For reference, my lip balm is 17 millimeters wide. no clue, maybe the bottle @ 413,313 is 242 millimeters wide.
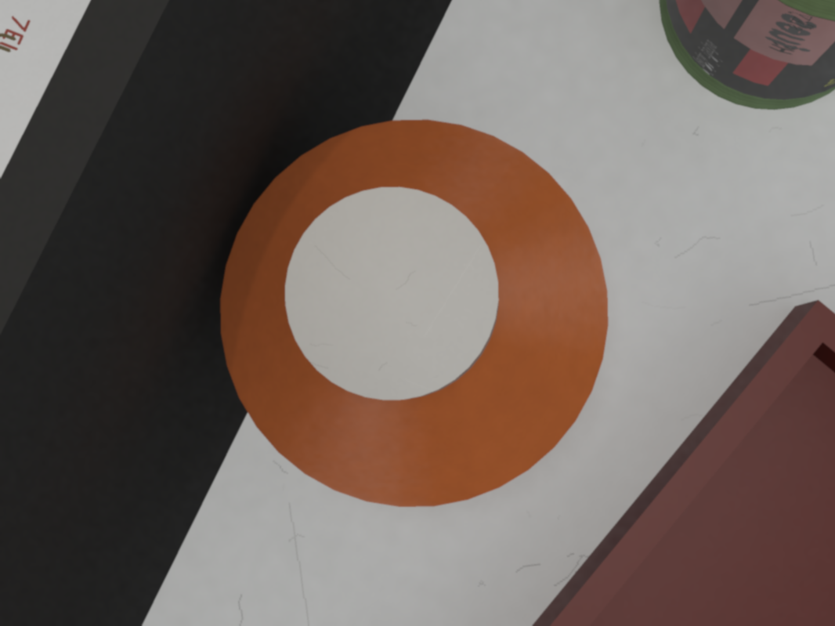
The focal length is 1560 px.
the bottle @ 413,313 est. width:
67 millimeters
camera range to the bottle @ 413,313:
219 millimeters
